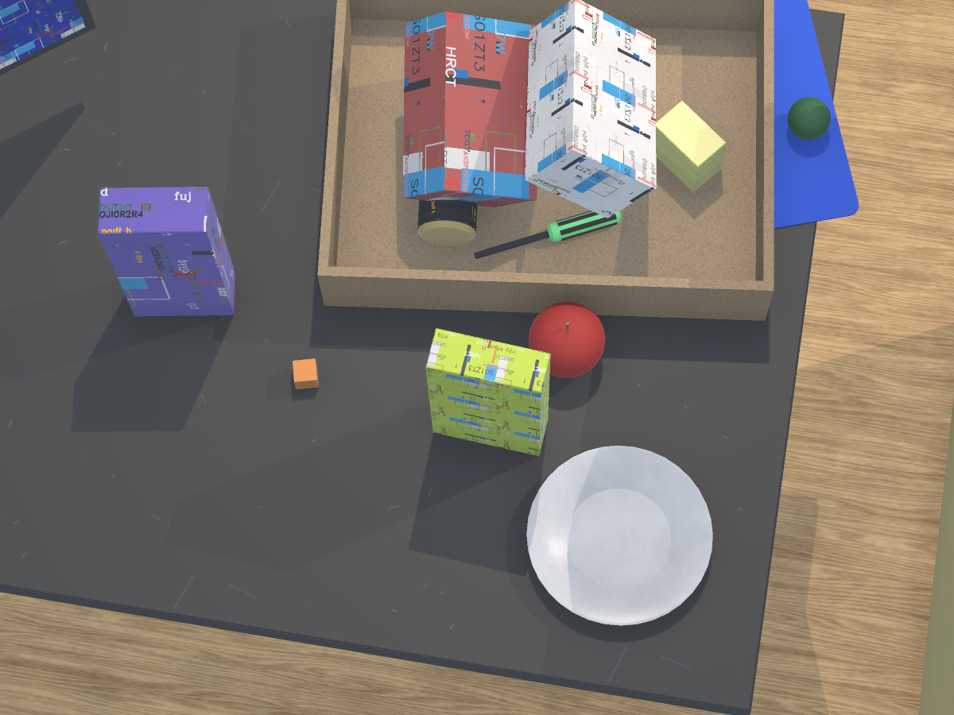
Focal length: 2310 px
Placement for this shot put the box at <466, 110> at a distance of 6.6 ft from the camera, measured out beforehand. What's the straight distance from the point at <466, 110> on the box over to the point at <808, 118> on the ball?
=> 1.1 ft
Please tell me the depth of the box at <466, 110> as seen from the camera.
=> 6.6 ft
